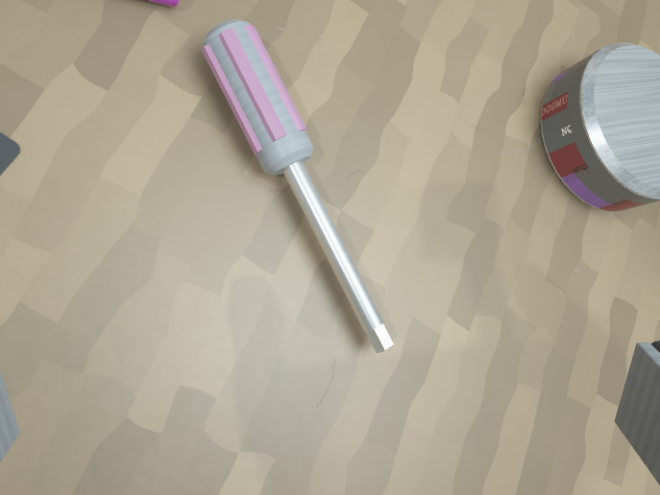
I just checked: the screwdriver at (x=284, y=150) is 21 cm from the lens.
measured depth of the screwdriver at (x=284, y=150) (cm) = 21
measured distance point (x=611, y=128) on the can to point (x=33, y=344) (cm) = 27
